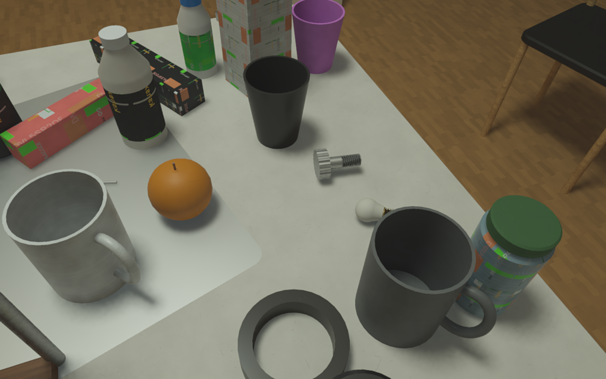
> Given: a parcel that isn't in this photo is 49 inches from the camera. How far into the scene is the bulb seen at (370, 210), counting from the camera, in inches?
20 inches
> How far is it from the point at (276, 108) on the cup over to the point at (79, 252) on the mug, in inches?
11 inches
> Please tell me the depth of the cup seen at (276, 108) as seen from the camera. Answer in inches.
21 inches
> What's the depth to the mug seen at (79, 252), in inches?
15 inches
